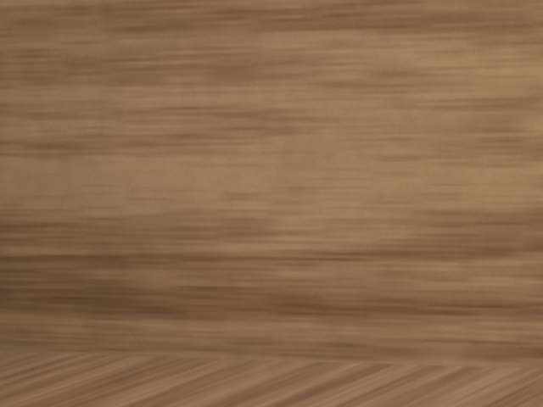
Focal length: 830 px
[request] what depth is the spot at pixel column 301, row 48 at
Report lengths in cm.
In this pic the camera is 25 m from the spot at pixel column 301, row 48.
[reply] It looks closer to 24.9 cm, so I'd double-check that 25 m.
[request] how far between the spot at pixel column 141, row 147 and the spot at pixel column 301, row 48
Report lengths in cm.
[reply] Around 6.1 cm
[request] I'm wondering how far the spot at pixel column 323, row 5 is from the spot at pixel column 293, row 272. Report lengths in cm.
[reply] Around 8.6 cm
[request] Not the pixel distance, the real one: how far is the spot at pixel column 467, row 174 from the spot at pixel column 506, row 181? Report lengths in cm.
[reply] Around 1.2 cm
